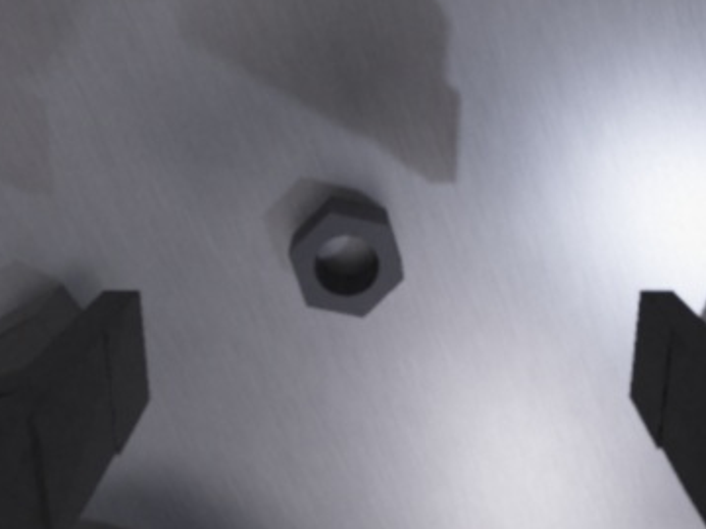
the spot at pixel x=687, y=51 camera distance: 190 millimetres.
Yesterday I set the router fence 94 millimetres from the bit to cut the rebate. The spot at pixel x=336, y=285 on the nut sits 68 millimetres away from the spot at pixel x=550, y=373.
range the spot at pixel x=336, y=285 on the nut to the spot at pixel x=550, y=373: 68 millimetres.
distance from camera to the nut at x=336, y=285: 206 millimetres.
